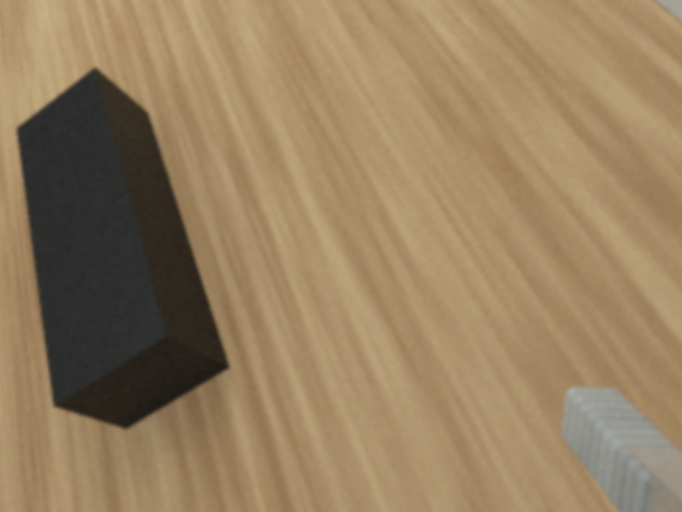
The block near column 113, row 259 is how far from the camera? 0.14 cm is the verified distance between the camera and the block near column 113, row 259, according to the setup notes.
It looks closer to 24.7 cm, so I'd double-check that 0.14 cm.
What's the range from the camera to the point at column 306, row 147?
~28.1 cm.
